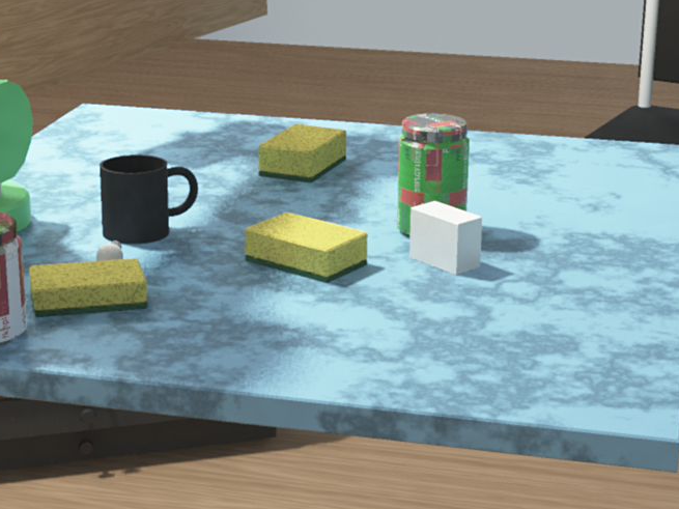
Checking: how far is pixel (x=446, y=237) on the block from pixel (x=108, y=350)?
Approximately 0.39m.

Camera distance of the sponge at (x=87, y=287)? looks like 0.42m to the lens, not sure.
Approximately 1.51m.

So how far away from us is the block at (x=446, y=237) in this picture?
Approximately 1.63m.

